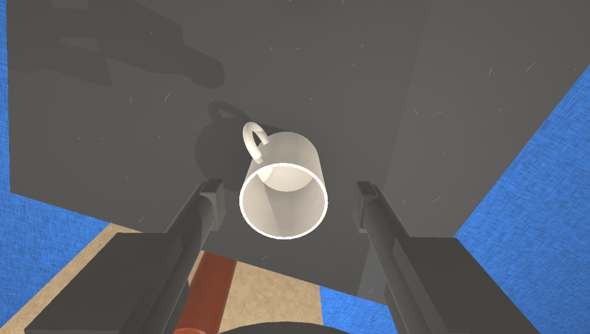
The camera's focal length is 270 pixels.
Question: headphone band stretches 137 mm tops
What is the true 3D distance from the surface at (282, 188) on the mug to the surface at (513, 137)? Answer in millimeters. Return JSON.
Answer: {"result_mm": 320}

